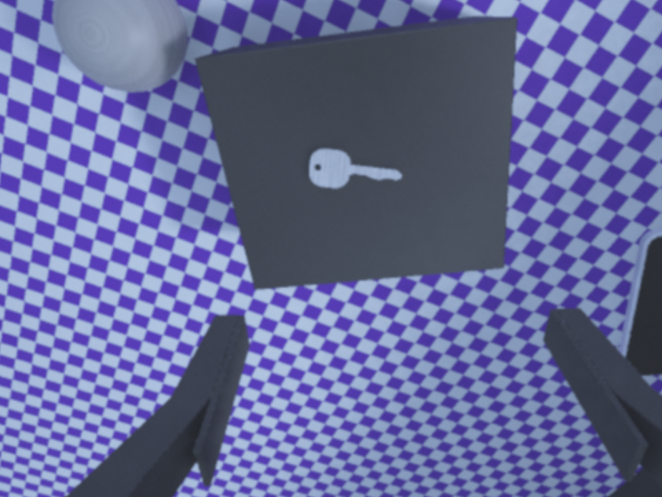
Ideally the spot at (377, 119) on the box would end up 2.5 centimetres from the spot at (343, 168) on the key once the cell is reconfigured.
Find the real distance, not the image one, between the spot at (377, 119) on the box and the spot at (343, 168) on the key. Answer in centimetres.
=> 3.2
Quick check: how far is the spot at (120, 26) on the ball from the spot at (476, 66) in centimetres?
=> 17.7
